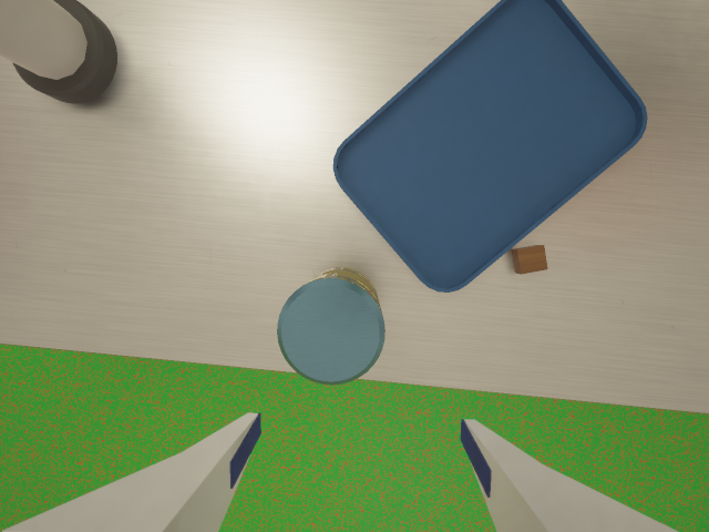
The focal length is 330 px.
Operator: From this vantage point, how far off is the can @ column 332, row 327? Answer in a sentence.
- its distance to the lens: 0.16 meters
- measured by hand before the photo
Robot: The depth is 0.16 meters.
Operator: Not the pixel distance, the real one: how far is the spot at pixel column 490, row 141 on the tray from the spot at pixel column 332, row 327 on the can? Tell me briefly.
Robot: 0.168 meters
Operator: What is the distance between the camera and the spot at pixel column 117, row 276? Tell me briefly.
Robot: 0.243 meters.
